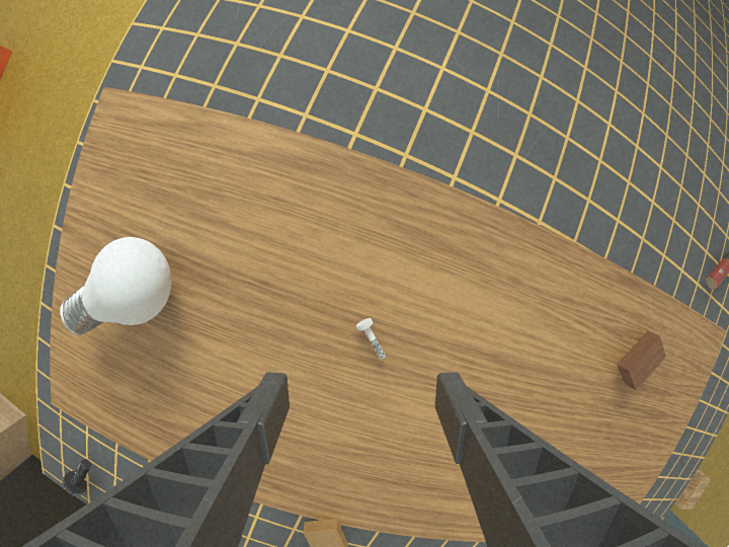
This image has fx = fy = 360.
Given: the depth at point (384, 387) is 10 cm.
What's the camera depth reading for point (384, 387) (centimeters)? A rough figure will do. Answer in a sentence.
The stated value is 10 cm.

